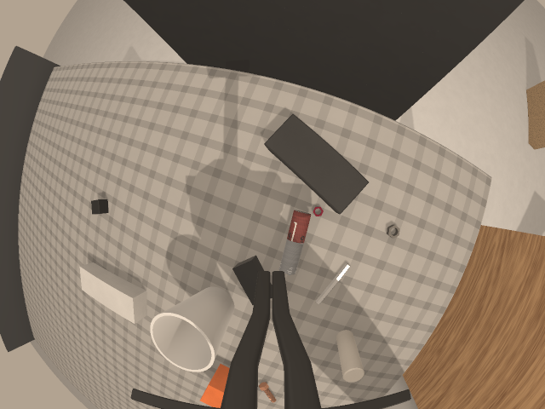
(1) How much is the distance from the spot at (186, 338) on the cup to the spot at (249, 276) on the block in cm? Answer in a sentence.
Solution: From the spot at (186, 338) on the cup to the spot at (249, 276) on the block it is 10.2cm.
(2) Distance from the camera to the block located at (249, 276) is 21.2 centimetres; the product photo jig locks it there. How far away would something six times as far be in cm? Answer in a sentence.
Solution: Going by the figure you gave, it's 127.2cm.
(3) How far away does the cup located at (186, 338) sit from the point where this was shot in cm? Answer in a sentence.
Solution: The distance between the lens and the cup located at (186, 338) is 19.2cm.
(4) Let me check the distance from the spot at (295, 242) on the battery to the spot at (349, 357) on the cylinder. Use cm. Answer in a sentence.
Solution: The spot at (295, 242) on the battery and the spot at (349, 357) on the cylinder are 12.7cm apart.
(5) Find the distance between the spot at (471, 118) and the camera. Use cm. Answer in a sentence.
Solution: The camera is separated from the spot at (471, 118) by 87.9cm.
